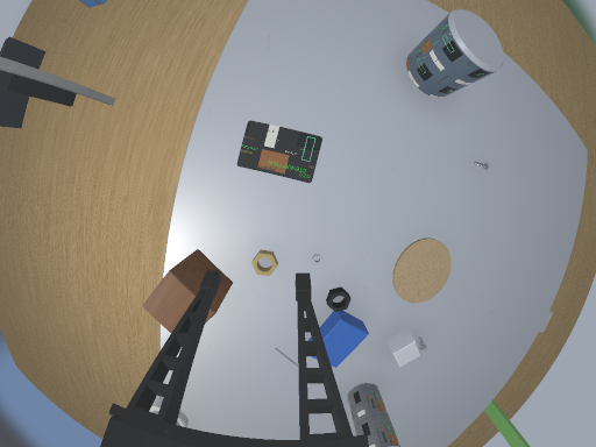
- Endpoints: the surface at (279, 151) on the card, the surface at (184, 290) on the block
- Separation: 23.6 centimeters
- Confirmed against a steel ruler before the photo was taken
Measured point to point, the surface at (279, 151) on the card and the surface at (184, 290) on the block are 23.6 centimeters apart.
